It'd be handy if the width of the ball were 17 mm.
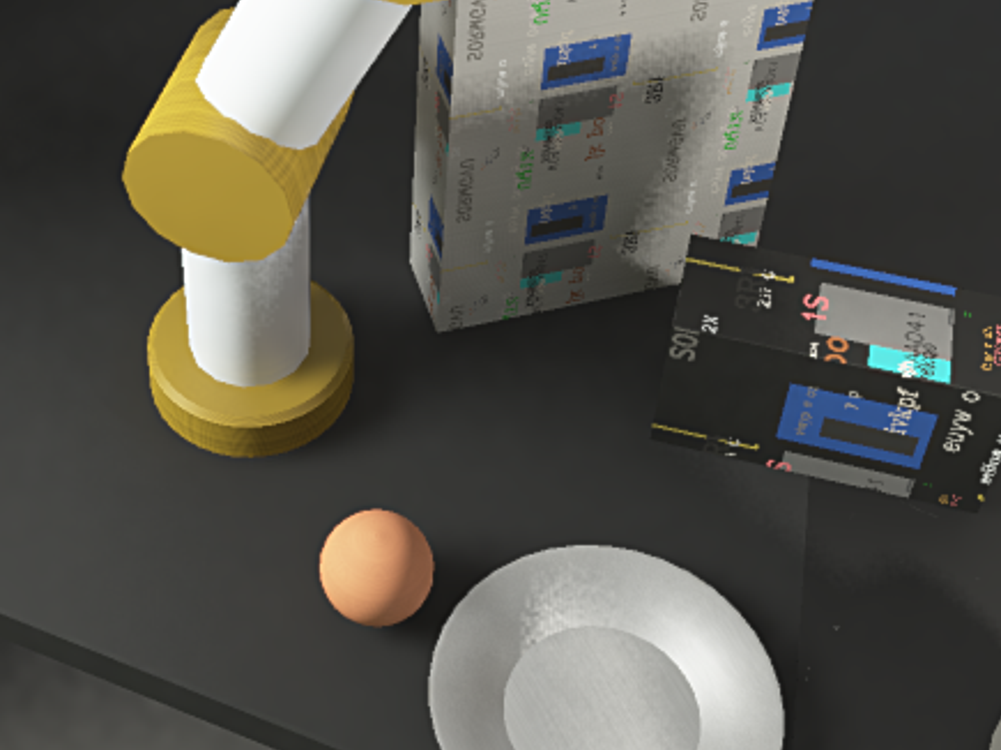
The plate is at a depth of 934 mm.
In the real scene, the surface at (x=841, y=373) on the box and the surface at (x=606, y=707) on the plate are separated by 204 mm, point to point.
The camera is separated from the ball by 935 mm.
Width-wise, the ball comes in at 54 mm.
